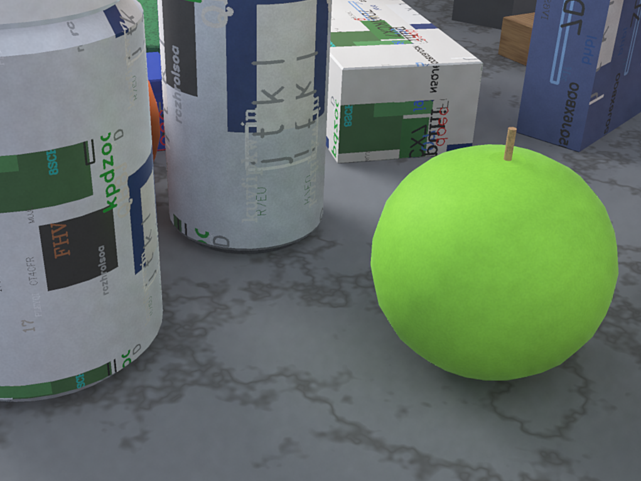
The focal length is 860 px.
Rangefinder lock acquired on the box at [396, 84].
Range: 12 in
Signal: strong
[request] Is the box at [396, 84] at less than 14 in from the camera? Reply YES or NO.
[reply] YES
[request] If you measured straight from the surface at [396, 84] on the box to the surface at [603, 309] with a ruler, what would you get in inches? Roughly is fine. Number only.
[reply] 5
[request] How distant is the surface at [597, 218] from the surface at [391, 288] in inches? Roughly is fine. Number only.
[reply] 2
